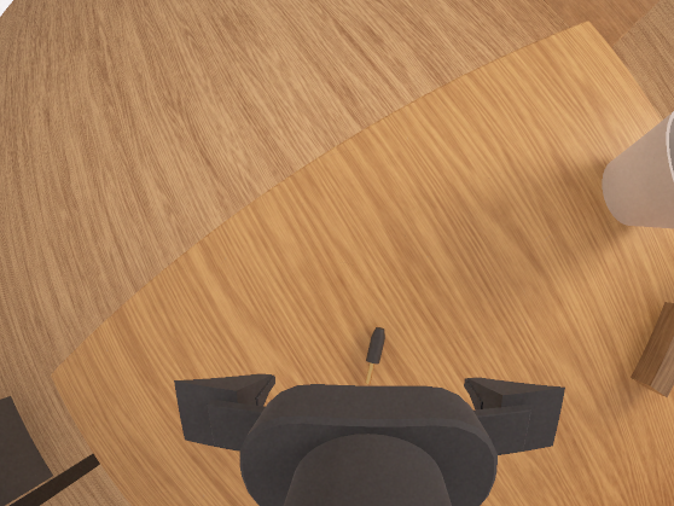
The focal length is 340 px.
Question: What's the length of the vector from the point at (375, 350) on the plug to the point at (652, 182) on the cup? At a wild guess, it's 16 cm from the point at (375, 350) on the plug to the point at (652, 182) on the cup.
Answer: about 23 cm

